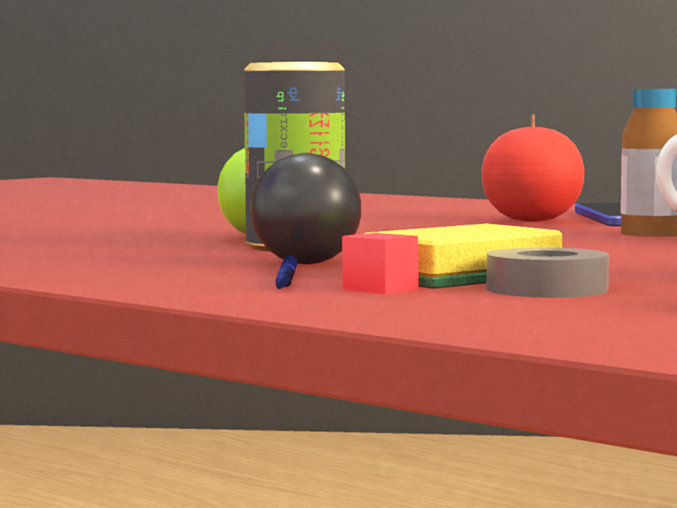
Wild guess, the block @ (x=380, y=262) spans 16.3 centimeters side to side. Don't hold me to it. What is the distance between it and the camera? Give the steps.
True span: about 3.9 cm
Edge pixels: (343, 263), (417, 263)
Span in the image = 417 - 343 = 74 px
Focal length: about 1520 px
Distance = focal length * true span / span in the image = 1520 * 3.9 / 74 = 80.1 cm
